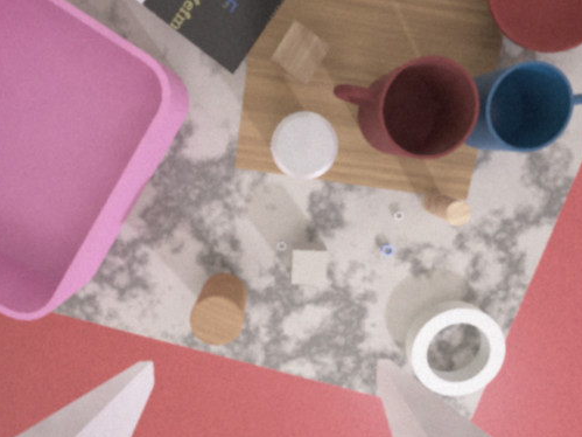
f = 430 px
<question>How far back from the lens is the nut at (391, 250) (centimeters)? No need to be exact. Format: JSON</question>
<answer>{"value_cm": 49}</answer>
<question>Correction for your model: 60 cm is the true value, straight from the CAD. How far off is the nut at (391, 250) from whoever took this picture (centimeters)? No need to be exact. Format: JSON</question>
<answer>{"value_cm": 60}</answer>
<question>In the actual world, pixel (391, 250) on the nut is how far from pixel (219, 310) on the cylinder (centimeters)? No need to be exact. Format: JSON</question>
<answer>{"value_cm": 25}</answer>
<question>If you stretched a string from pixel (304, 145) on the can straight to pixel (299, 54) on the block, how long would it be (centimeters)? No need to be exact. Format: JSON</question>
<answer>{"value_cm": 15}</answer>
